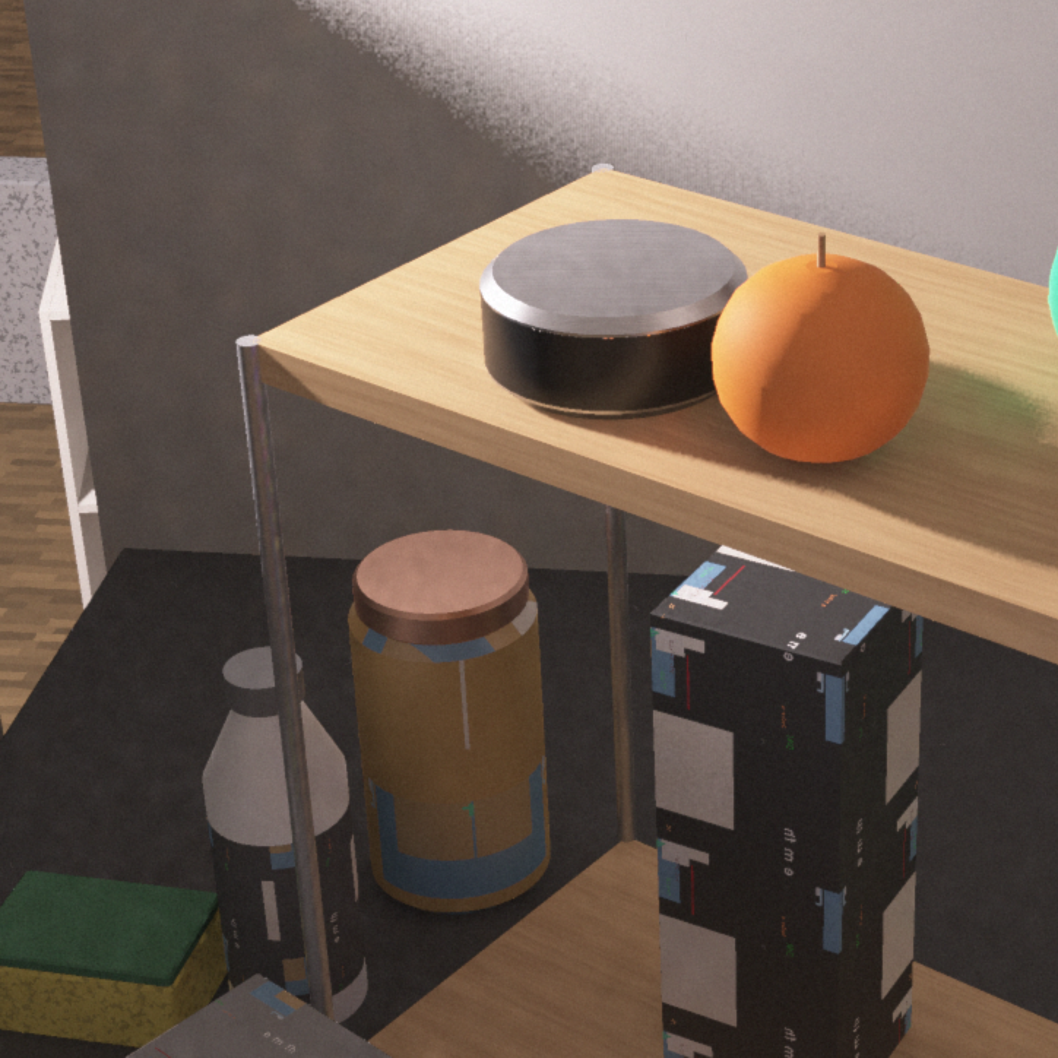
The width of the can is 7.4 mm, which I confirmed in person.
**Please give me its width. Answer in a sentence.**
It looks closer to 7.4 centimeters, so I'd double-check that 7.4 mm.

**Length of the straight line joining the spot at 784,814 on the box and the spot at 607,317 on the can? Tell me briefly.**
approx 21.8 centimeters

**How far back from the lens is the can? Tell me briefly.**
Maybe 79.5 centimeters.

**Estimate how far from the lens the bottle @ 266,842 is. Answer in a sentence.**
It's about 100.9 centimeters away.

